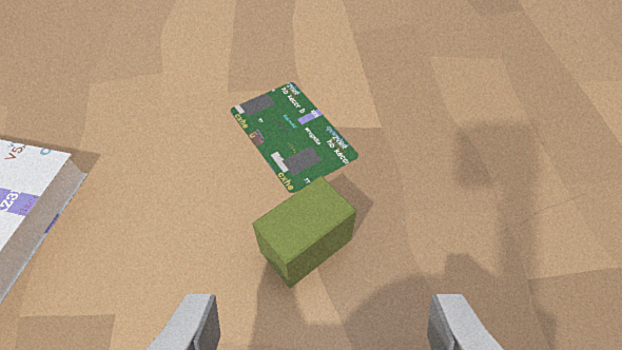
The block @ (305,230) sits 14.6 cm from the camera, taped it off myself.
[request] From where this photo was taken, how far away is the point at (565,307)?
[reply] 15.7 cm
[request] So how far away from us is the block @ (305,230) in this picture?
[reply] 14.6 cm
